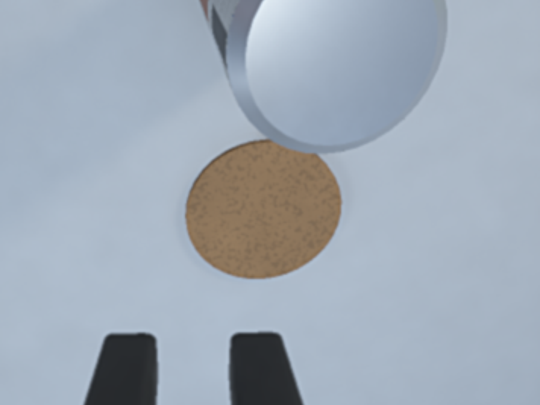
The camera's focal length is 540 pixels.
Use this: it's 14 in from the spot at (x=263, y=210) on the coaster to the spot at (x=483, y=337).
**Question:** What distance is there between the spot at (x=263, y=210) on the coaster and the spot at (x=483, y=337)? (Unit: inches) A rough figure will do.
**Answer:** 14 in

